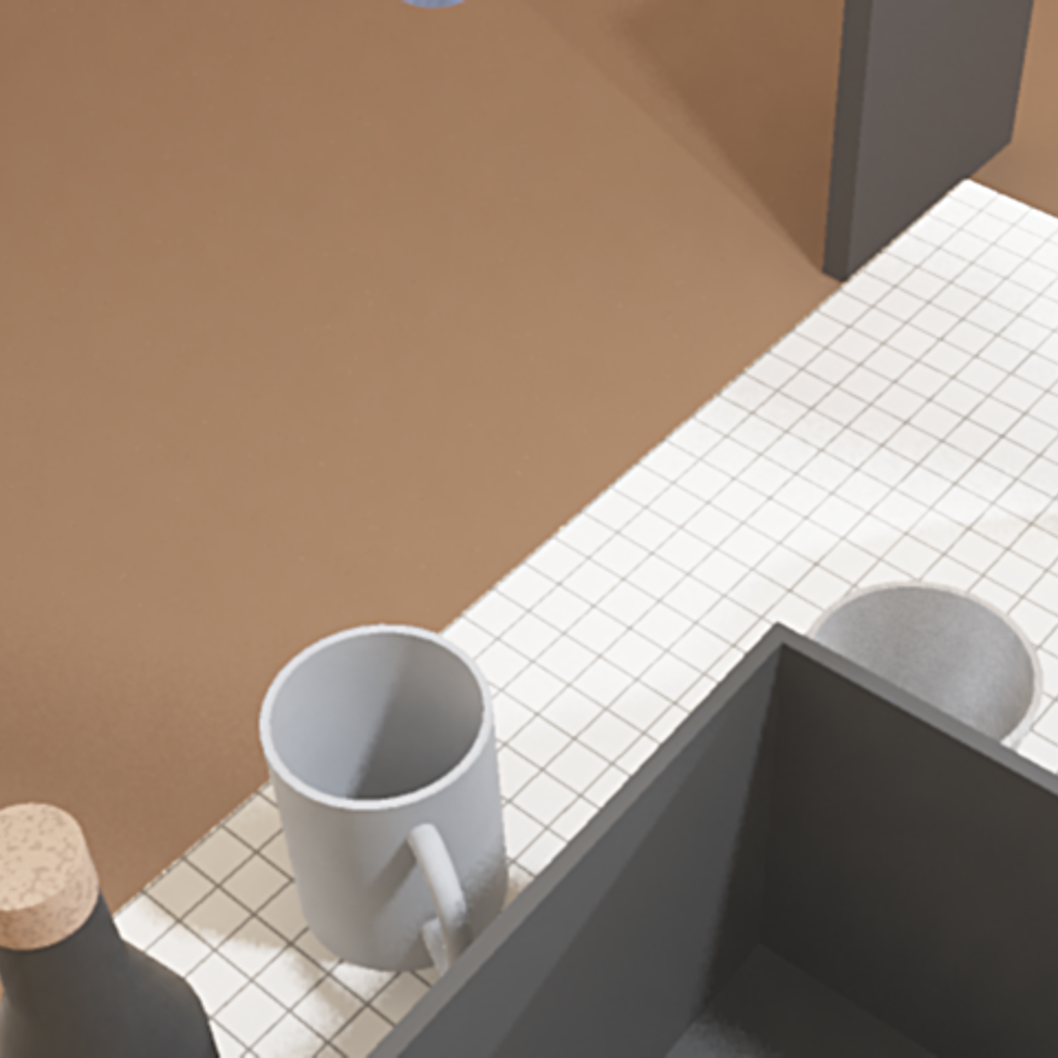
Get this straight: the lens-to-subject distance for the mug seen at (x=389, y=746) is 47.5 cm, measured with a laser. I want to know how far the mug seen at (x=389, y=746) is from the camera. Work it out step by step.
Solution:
Distance from the camera = 47.5 cm (given)
No estimate is needed, so the answer is 47.5 cm.
